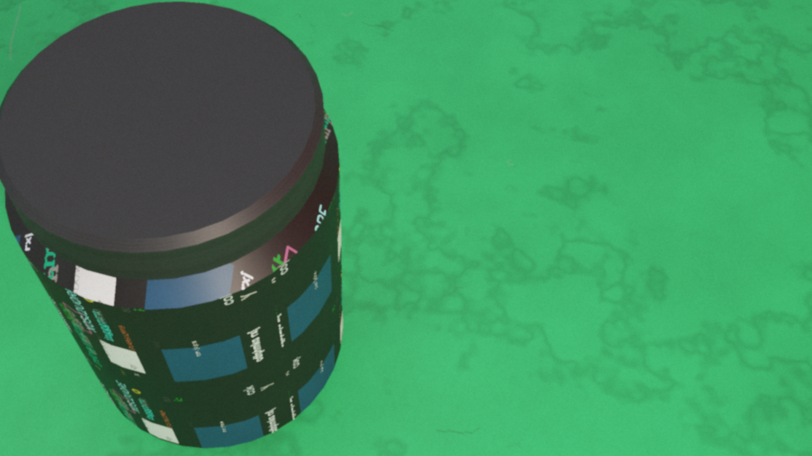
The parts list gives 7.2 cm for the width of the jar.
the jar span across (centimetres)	7.2
